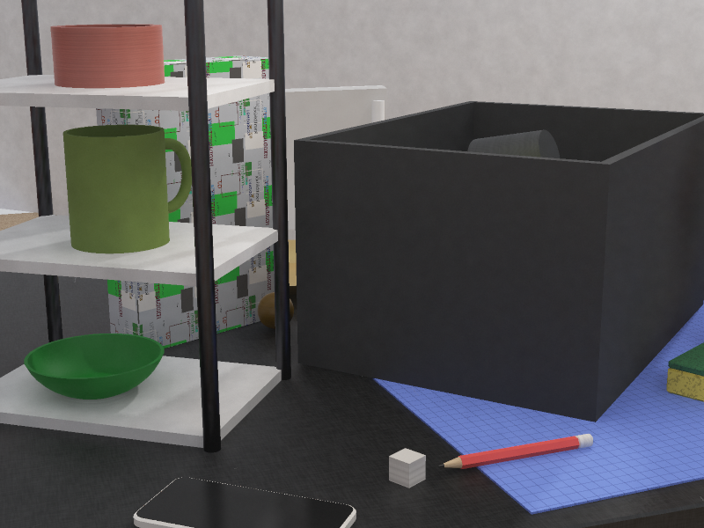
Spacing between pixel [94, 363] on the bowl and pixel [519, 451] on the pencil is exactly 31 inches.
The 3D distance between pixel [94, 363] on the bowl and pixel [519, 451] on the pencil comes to 31 inches.
